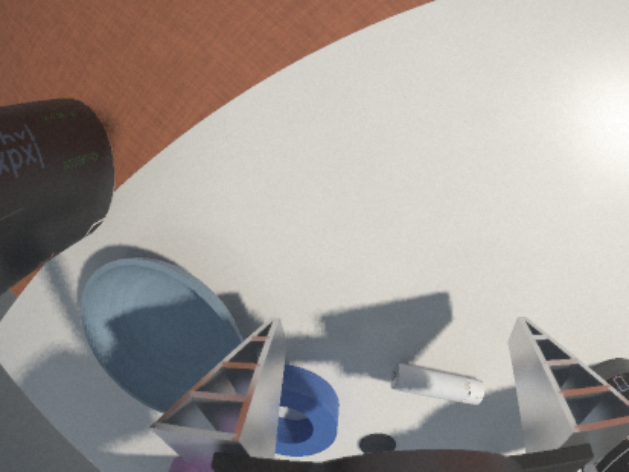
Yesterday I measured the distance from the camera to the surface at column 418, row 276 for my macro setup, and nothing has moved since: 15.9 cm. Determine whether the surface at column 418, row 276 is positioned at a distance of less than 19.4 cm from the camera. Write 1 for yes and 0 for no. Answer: 1
